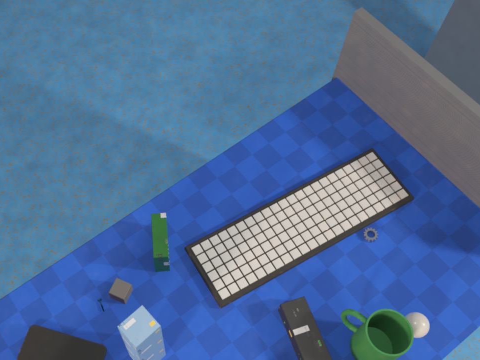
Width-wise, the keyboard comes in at 12.9 cm.
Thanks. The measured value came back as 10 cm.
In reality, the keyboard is 10 cm wide.
